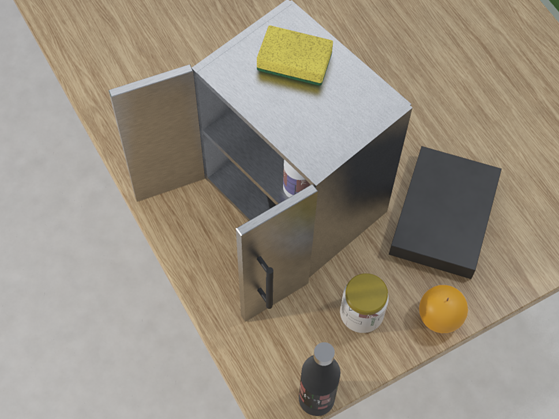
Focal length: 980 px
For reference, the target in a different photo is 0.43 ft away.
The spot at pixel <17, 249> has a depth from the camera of 9 ft.
